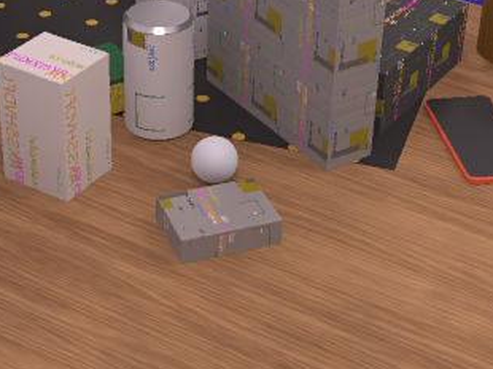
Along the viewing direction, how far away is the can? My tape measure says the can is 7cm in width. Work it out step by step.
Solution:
Real span = 7.0 cm, as given
Endpoints: (124, 70), (193, 70)
Apparent span = 193 - 124 = 69 px
Focal length ~ 1290 px
Depth = focal length * real span / apparent span = 1290 * 7.0 / 69 = 130.9 cm
